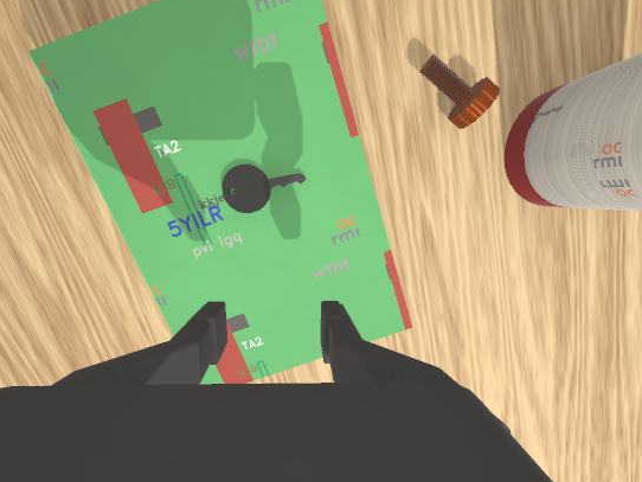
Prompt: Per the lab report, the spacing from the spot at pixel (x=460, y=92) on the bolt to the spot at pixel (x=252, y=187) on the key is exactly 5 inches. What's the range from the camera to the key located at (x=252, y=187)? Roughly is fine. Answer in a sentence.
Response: That's 6 inches.

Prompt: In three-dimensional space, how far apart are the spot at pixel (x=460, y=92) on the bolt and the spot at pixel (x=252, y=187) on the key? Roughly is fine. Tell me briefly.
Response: Straight line: 5 inches.

